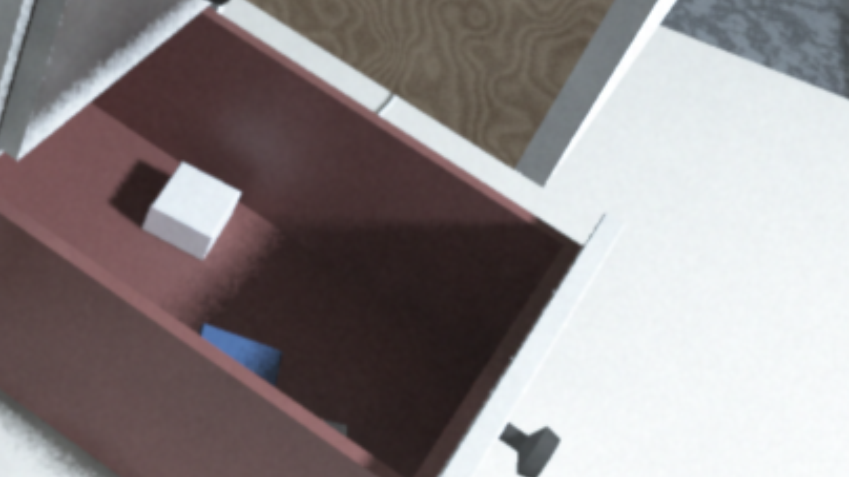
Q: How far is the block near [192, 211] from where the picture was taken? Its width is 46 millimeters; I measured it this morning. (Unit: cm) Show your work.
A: Physical size ≈ 4.6 cm (from the question)
Opposite edges: (160, 194), (221, 226)
Apparent size = √((221 - 160)² + (226 - 194)²) = 69 px
Focal length ≈ 1580 px
Depth = focal length × physical size / apparent size = 1580 × 4.6 / 69 = 105.3 cm
